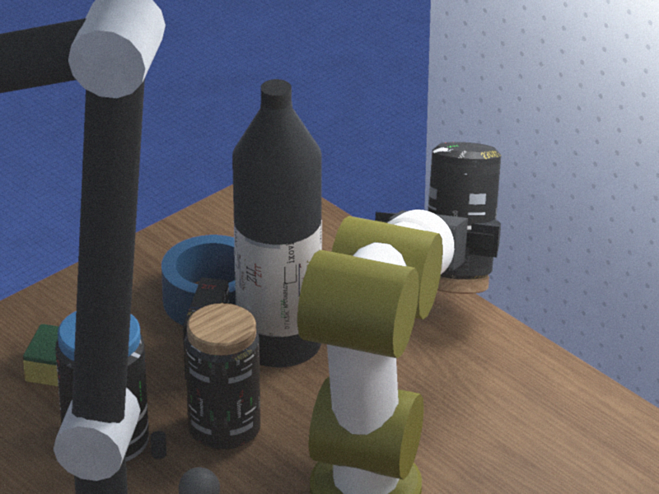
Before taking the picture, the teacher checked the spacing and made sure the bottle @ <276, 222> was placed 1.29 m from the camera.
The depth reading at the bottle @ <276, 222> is 1.29 m.
